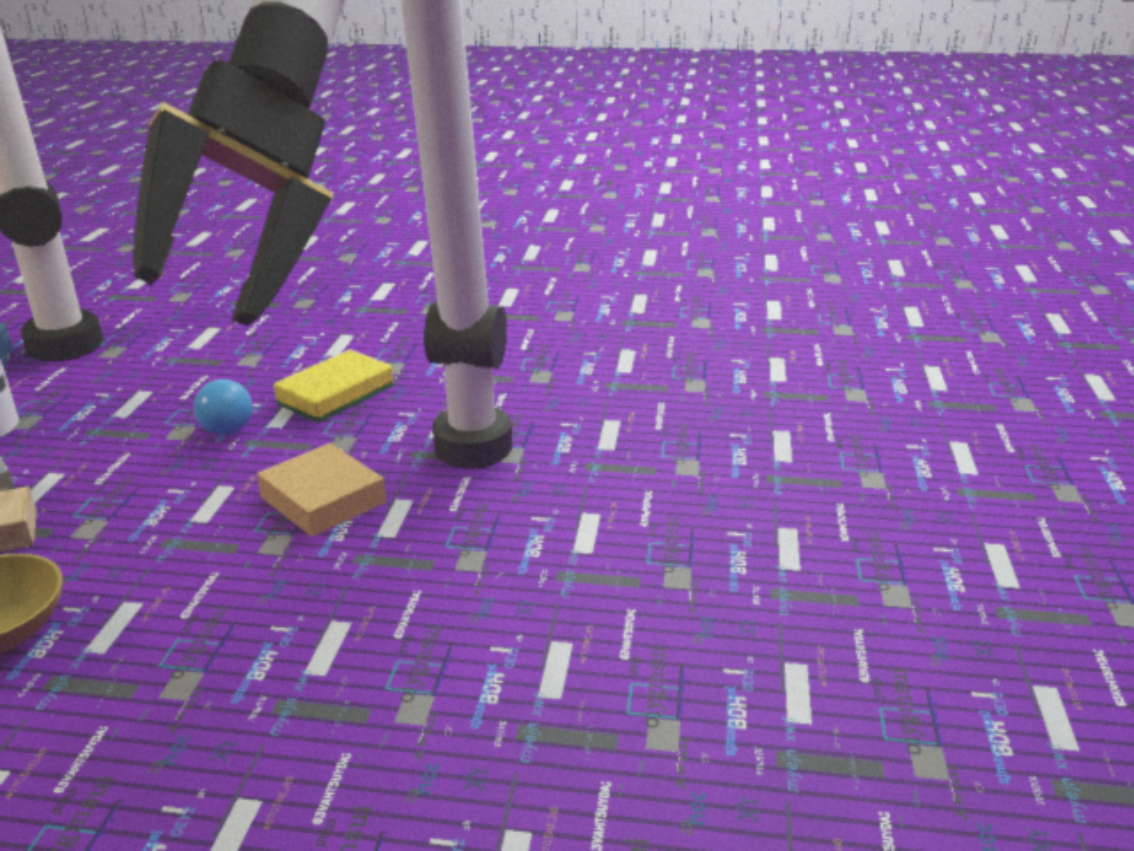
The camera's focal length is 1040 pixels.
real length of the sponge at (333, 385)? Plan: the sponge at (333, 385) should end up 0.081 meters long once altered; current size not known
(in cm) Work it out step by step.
Distance from the camera: about 112.1 cm
Endpoints: (285, 408), (385, 363)
Span in the image = sqrt((385 - 285)^2 + (408 - 363)^2) = 110 px
Physical span = distance from the camera * span in the image / focal length = 112.1 * 110 / 1040 = 11.9 cm
